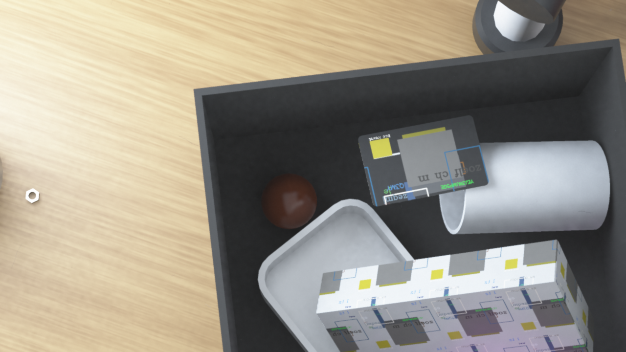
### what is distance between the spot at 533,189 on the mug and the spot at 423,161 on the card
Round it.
~8 cm

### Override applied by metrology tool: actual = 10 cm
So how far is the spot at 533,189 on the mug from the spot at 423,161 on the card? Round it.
10 cm

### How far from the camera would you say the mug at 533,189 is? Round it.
~161 cm

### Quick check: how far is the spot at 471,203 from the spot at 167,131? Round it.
~31 cm

